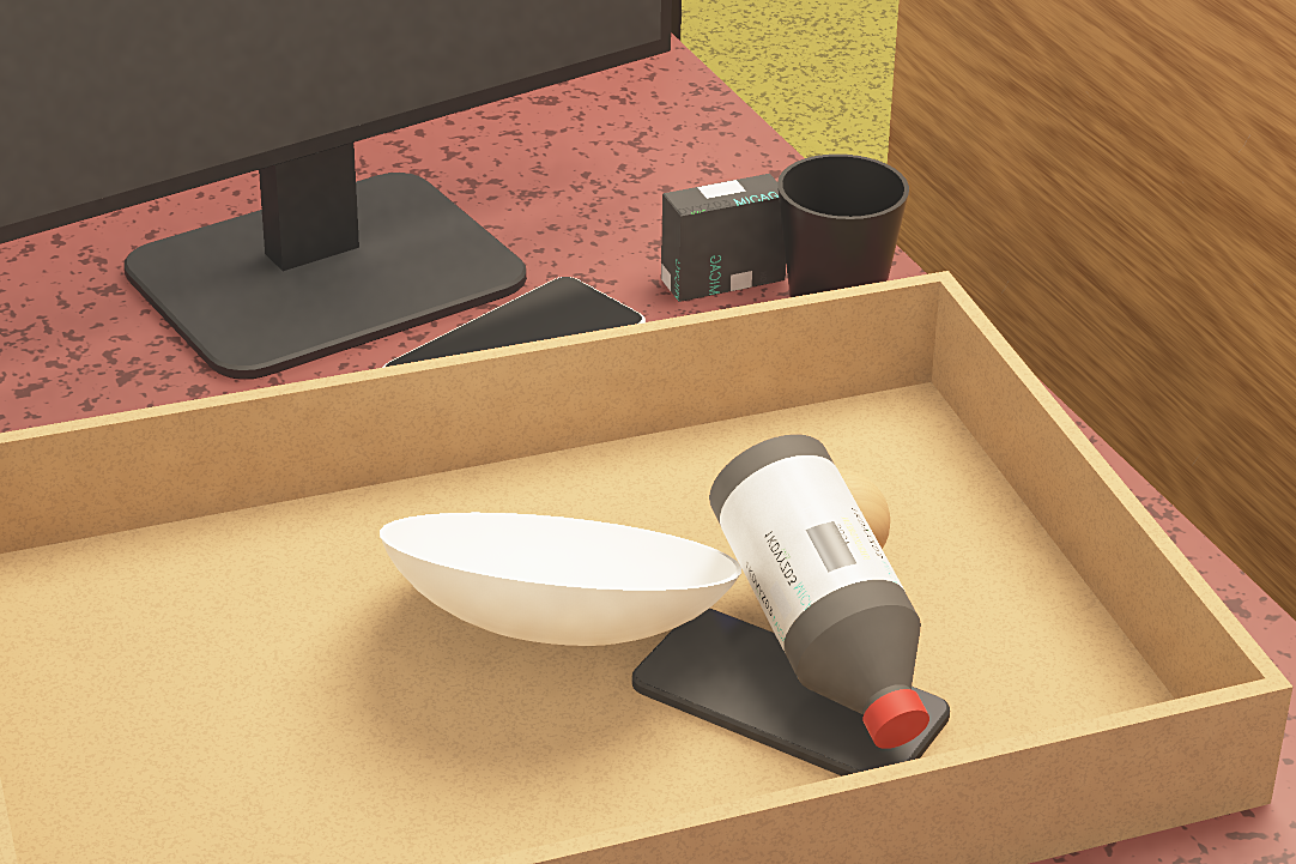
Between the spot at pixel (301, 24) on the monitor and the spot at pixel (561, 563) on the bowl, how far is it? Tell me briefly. It's about 38 centimeters.
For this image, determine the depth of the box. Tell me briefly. 167 centimeters from the camera.
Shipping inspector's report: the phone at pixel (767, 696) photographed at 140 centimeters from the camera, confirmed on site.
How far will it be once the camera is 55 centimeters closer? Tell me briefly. That would be 85 centimeters.
